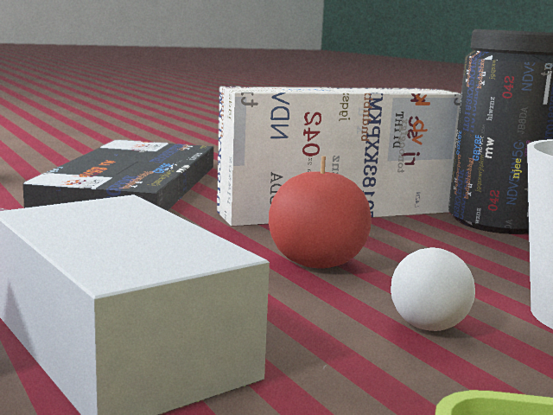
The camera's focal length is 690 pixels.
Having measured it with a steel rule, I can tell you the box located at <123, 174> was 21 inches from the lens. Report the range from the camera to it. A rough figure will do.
21 inches
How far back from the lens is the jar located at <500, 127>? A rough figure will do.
Approx. 19 inches
